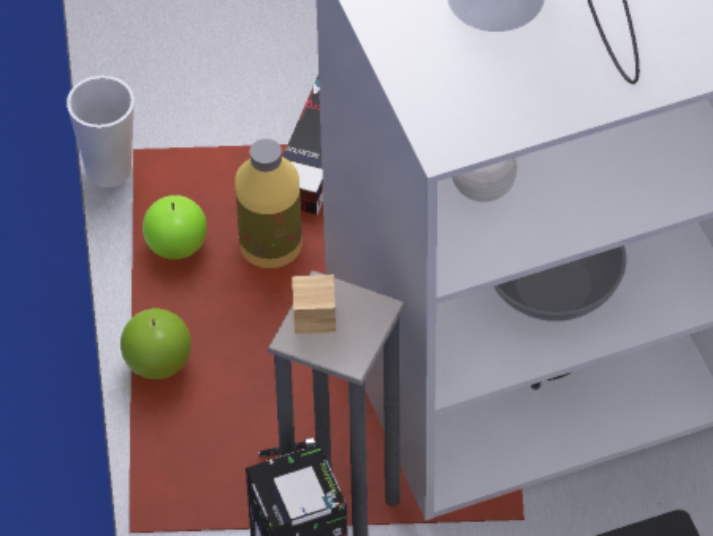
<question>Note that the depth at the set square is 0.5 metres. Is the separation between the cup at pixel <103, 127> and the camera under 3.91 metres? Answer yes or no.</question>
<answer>Yes</answer>
